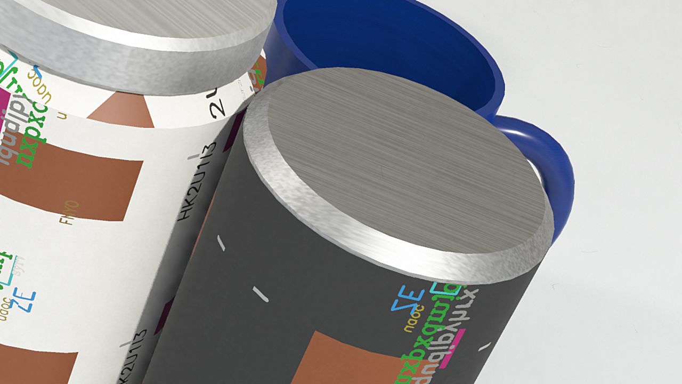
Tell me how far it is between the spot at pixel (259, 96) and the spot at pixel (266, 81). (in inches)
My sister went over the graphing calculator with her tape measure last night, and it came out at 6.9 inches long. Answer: Approximately 2.9 inches
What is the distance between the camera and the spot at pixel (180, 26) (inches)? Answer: Approximately 12.4 inches
